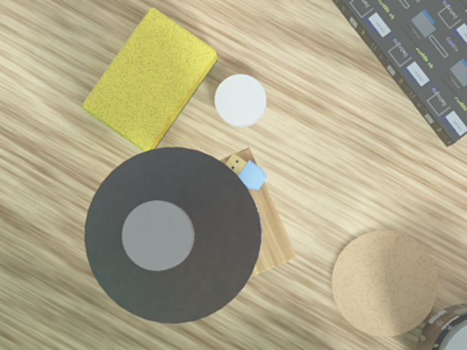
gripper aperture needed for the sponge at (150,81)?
2.8 inches.
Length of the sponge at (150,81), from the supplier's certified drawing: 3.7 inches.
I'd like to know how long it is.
3.7 inches.
